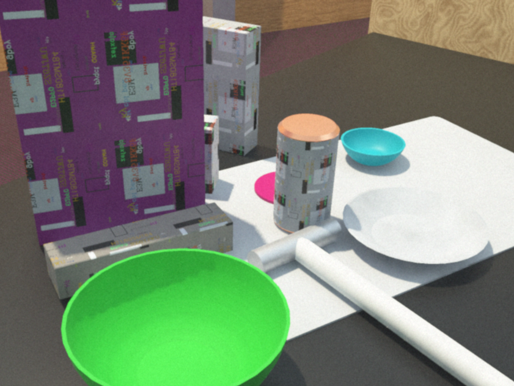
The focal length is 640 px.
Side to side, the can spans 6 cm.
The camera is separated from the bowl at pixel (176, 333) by 54 cm.
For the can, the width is 6 cm.
